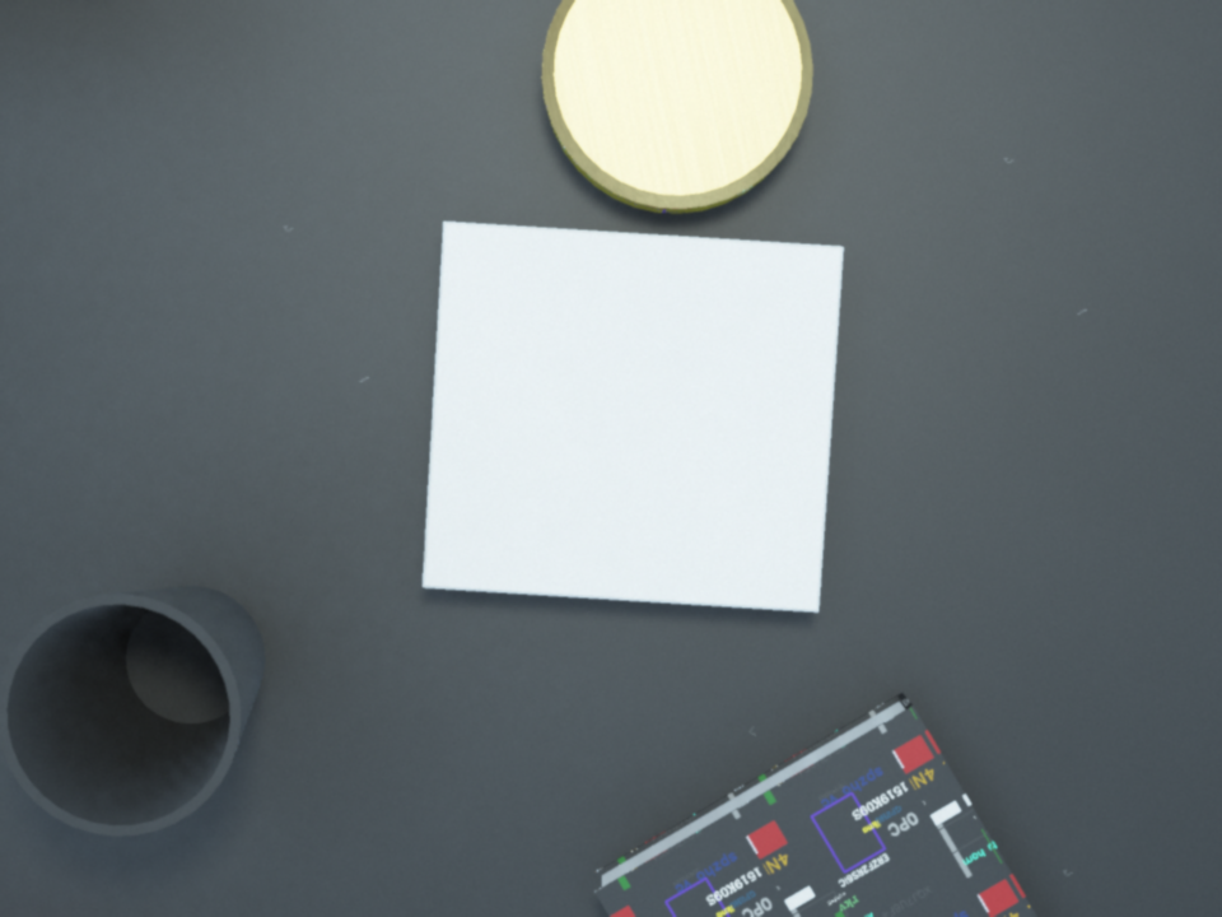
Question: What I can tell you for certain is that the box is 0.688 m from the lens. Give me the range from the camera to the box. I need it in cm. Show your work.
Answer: Distance from the camera ≈ 68.8 cm (your figure)
There's nothing to calculate: the depth is 68.8 cm.
